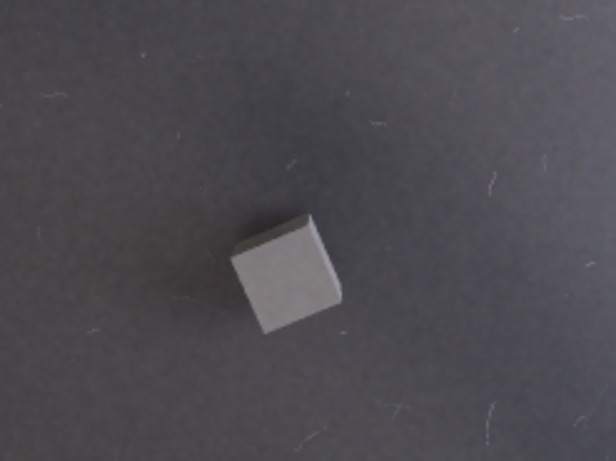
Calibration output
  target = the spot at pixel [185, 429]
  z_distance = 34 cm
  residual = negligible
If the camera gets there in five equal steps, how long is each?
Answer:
That comes to 6.8 cm.
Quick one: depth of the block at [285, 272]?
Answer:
The camera is 30.7 cm from the block at [285, 272].
